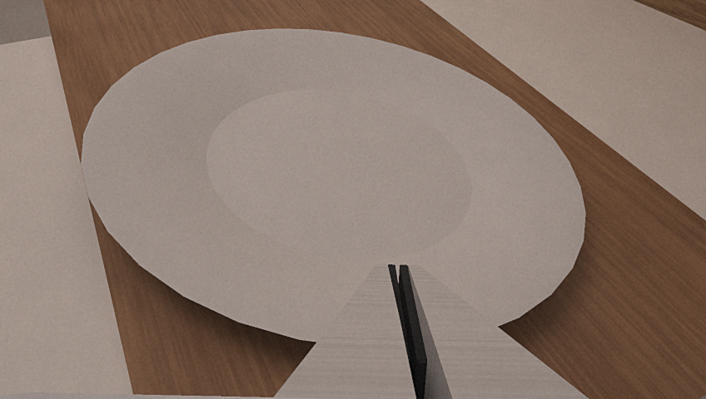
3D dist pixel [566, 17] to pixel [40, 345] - 464 mm.
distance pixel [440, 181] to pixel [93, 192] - 145 mm.
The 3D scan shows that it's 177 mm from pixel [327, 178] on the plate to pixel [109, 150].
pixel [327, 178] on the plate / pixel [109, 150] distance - 177 mm.
